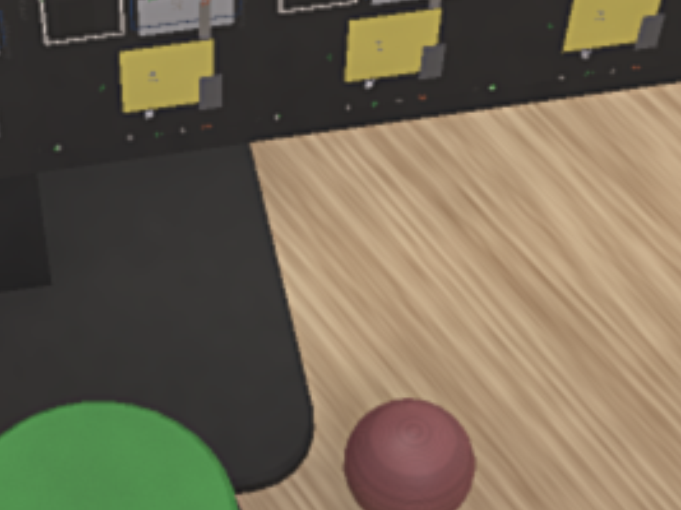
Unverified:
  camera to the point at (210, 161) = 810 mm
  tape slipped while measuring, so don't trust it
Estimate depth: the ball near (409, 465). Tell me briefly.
Maybe 598 mm.

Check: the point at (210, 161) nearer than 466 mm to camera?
nope

